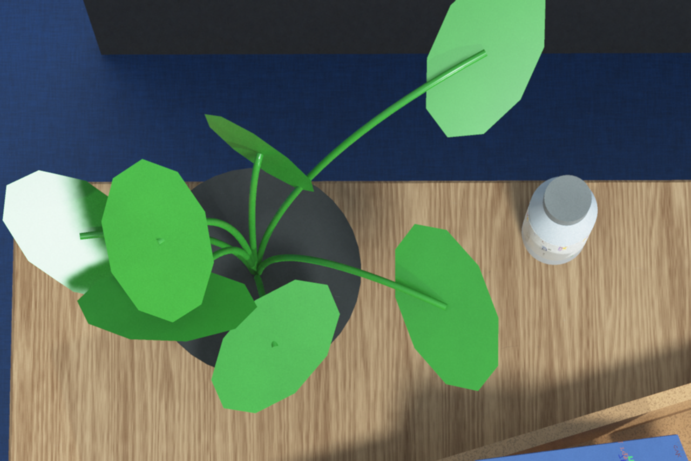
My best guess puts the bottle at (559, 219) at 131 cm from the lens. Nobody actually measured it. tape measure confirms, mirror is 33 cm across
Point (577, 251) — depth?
About 170 cm
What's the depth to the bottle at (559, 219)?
About 162 cm
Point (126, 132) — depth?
About 247 cm
